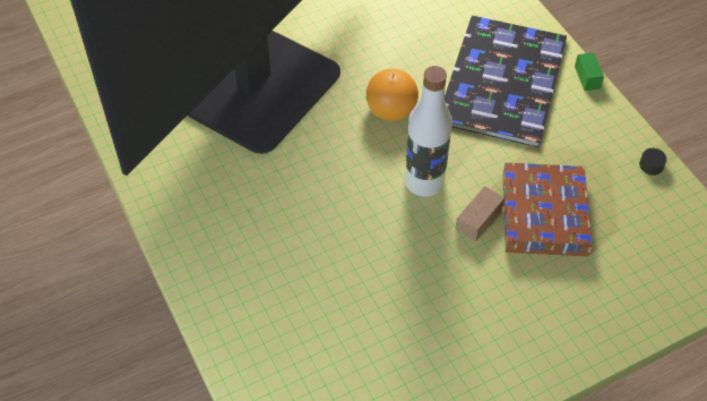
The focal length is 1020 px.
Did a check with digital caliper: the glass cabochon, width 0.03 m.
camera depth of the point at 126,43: 1.2 m
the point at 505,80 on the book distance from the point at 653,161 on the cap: 0.3 m
